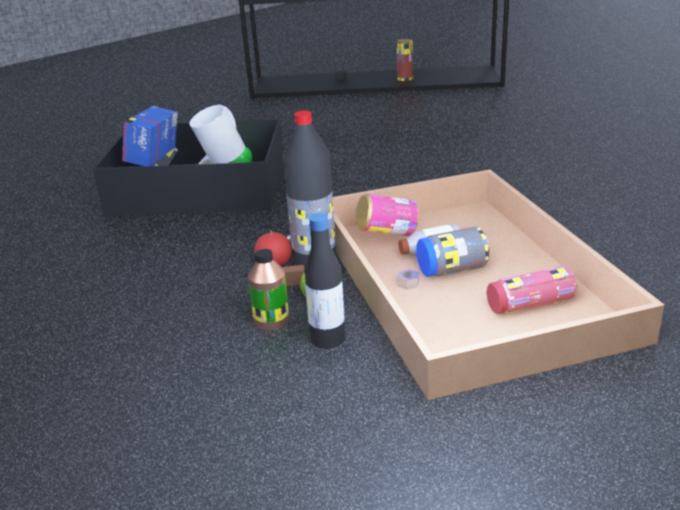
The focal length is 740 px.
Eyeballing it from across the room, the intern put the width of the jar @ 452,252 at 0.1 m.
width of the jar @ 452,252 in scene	0.08 m
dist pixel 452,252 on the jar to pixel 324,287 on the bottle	0.31 m
